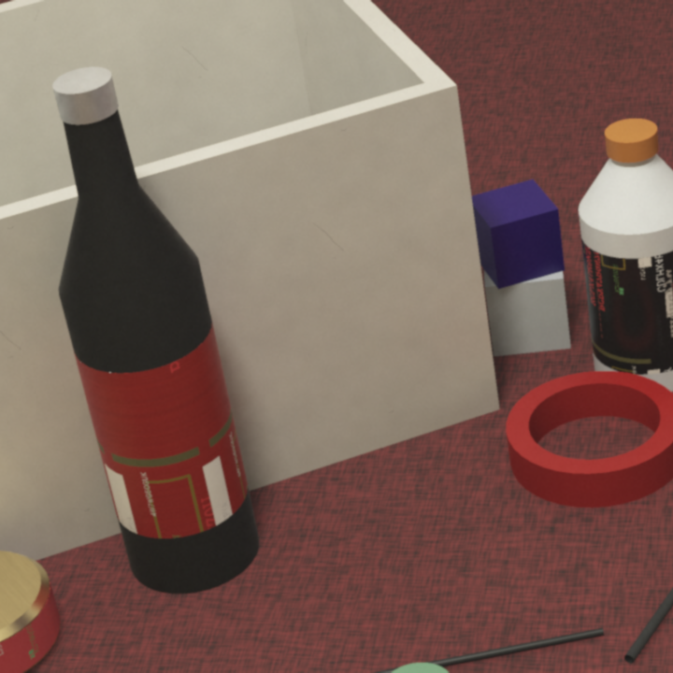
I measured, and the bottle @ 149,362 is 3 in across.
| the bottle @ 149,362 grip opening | 3 in |
